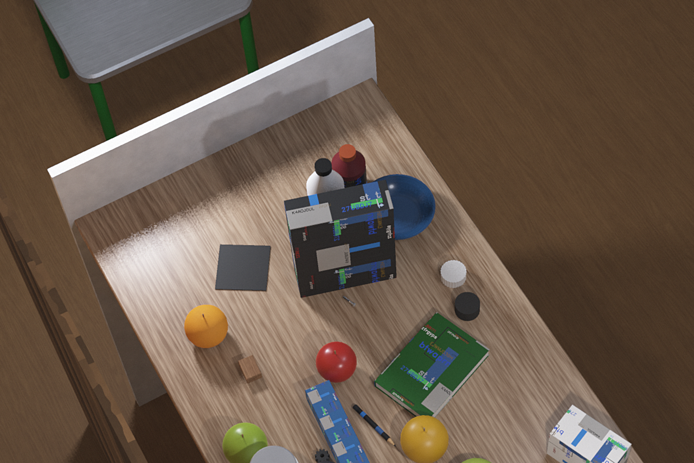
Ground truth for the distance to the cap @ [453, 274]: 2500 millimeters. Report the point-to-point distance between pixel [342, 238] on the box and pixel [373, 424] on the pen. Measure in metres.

It comes to 0.28 m.

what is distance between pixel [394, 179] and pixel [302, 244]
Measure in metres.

It comes to 0.28 m.

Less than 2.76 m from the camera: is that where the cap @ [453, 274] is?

Yes

